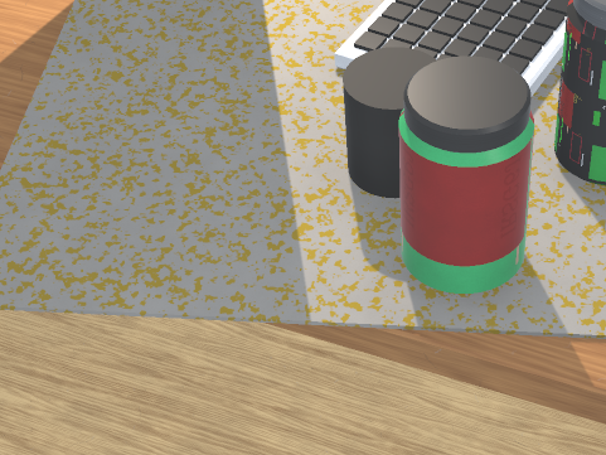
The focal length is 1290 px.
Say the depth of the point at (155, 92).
Its depth is about 867 mm.
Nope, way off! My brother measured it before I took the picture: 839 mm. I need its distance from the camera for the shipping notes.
Using the given value, 839 mm.
